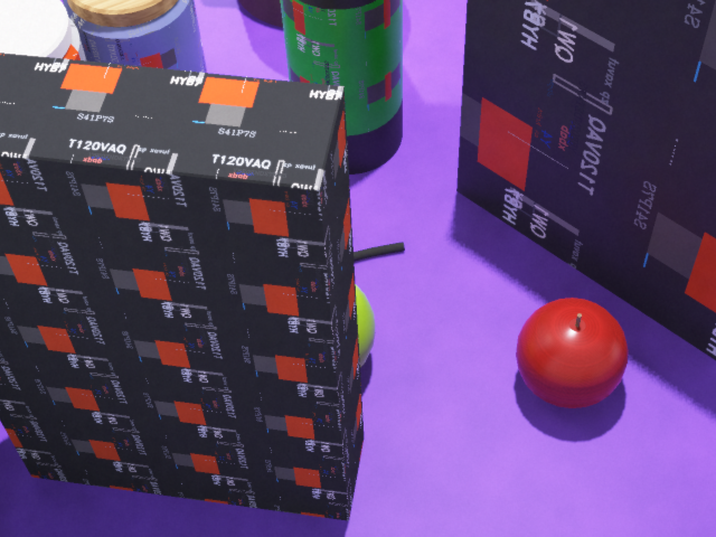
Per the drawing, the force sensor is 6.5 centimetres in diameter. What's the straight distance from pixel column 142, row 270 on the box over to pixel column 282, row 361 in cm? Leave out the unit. 8.2
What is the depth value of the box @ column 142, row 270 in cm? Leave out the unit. 50.9
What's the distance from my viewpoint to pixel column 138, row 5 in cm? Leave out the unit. 78.7
